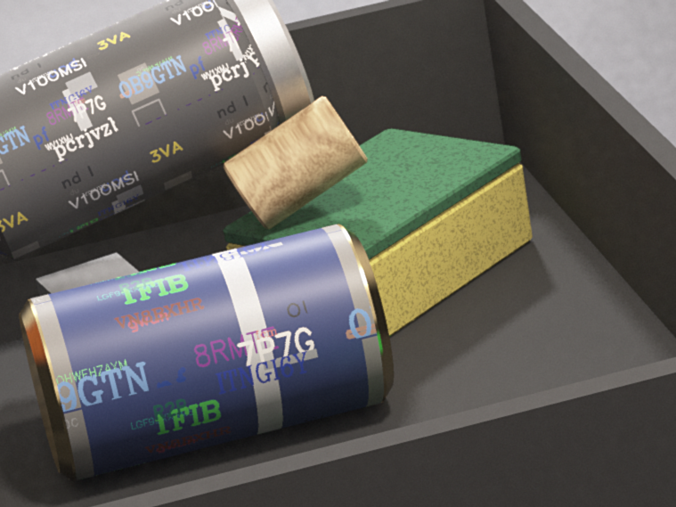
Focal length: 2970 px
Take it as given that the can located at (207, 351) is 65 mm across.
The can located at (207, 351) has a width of 65 mm.
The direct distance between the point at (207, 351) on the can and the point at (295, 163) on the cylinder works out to 116 mm.
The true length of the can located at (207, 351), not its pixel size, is 124 mm.
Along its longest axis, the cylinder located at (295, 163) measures 47 mm.
